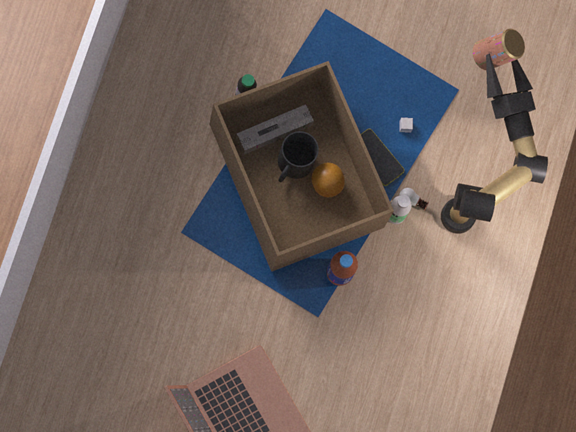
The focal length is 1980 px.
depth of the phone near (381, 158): 4.89 m
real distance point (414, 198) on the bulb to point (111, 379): 0.86 m
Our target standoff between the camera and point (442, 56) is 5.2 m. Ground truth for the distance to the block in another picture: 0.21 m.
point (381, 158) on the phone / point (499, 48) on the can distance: 0.44 m
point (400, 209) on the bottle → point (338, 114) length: 0.29 m
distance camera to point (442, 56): 4.98 m
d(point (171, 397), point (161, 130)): 0.72 m
